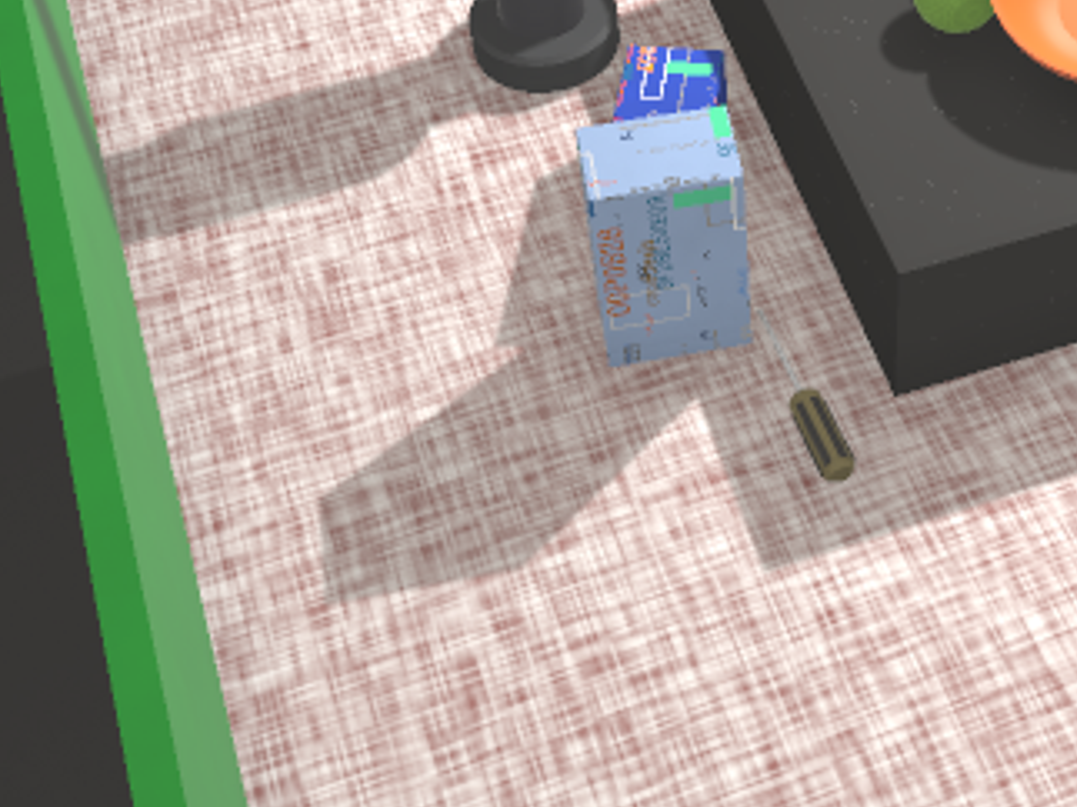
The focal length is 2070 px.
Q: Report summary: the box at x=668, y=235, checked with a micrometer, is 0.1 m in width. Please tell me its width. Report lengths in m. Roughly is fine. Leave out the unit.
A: 0.1
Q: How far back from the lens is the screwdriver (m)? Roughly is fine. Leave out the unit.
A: 1.3
